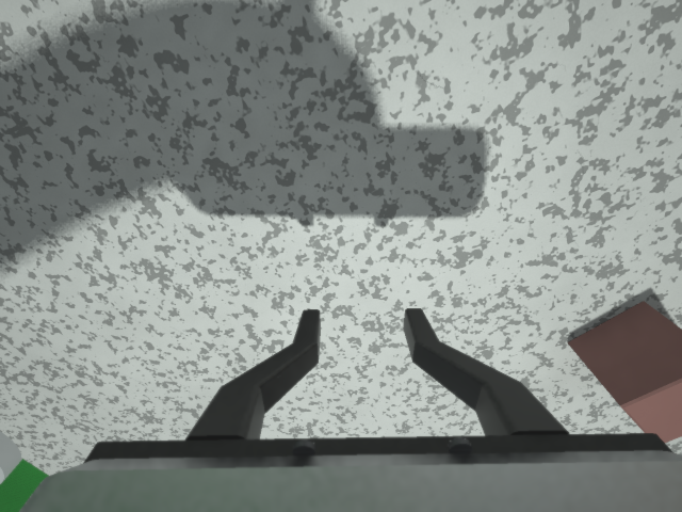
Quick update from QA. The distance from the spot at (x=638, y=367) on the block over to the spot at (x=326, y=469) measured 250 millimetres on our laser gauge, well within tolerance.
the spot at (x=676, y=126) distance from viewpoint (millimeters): 182
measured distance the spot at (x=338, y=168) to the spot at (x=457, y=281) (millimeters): 121
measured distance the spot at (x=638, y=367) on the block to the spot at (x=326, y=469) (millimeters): 250
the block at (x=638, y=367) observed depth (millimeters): 215
